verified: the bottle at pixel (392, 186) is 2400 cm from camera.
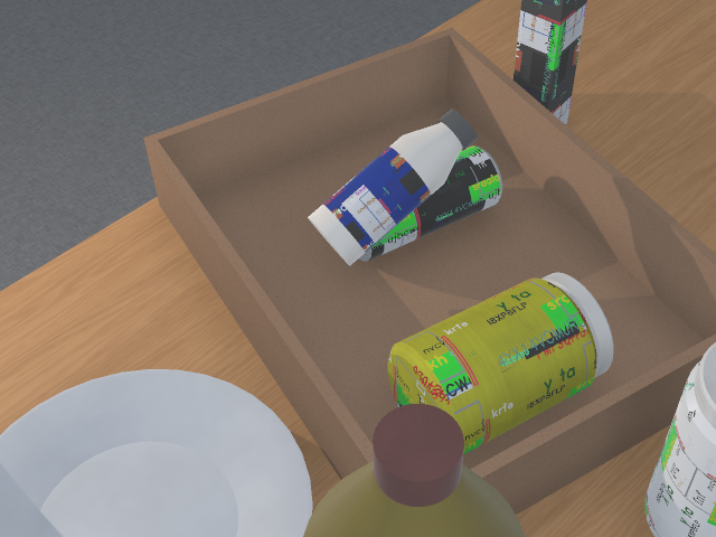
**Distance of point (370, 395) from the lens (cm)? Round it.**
It's roughly 71 cm from the lens.

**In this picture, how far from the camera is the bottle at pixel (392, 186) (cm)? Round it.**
Roughly 72 cm. The 2400 cm figure must have the wrong number or unit.

